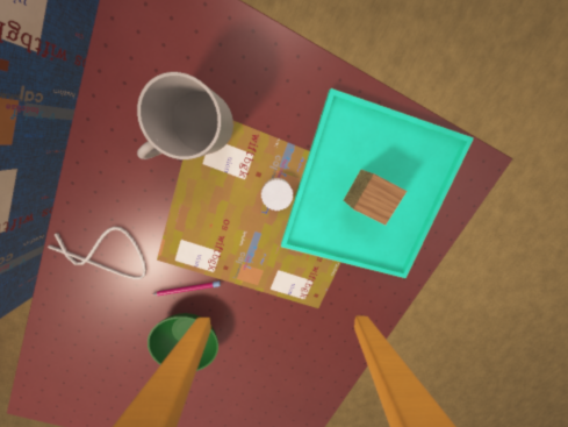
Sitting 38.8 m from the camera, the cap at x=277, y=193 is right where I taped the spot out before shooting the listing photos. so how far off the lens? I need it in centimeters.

I think there's been a mix-up: it looks like 38.8 centimeters, not 38.8 m.

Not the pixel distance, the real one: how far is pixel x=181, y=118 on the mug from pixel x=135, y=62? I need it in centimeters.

9.1 centimeters

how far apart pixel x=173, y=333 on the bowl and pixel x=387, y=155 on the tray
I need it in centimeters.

49.4 centimeters

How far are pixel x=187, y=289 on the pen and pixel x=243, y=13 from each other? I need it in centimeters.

42.8 centimeters

